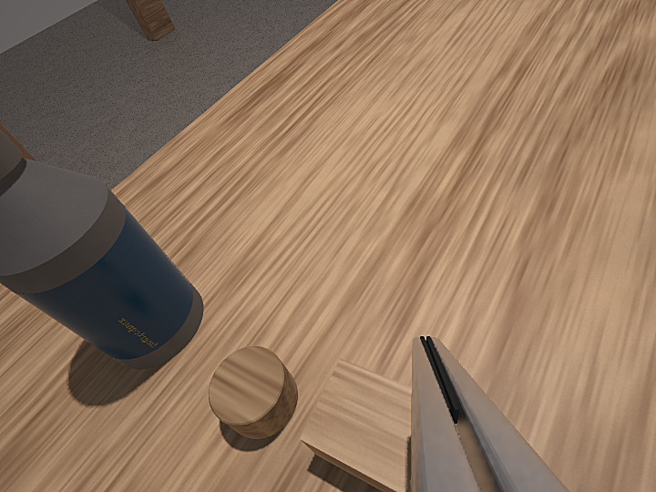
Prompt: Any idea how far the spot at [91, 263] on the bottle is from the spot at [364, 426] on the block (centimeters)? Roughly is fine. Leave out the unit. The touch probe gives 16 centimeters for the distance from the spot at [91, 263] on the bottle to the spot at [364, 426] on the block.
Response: 16

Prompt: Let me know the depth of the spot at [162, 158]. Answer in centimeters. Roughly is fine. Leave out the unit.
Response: 45

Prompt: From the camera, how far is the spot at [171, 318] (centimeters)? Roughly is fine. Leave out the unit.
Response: 26

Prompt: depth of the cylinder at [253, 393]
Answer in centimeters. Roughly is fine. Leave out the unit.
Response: 21

